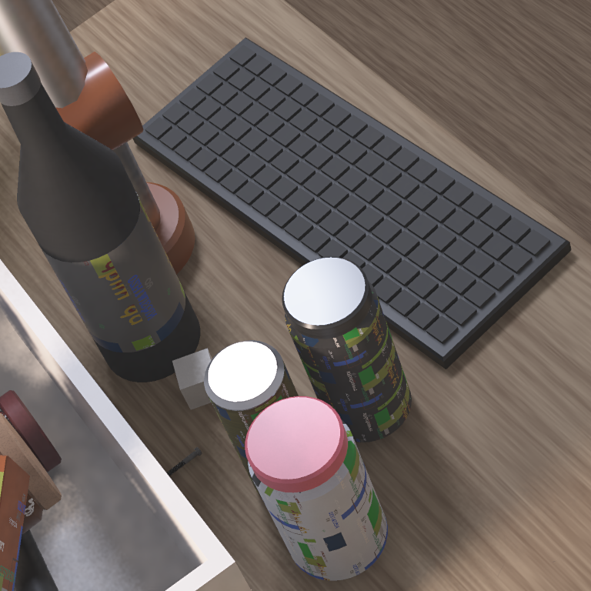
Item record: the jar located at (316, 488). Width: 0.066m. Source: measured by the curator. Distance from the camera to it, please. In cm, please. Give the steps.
True size ≈ 6.6 cm (your figure)
Opposite edges: (268, 509), (364, 467)
Apparent size = √((364 − 268)² + (509 − 467)²) = 105 px
Focal length ≈ 1800 px
Depth = focal length × true size / apparent size = 1800 × 6.6 / 105 = 113.1 cm
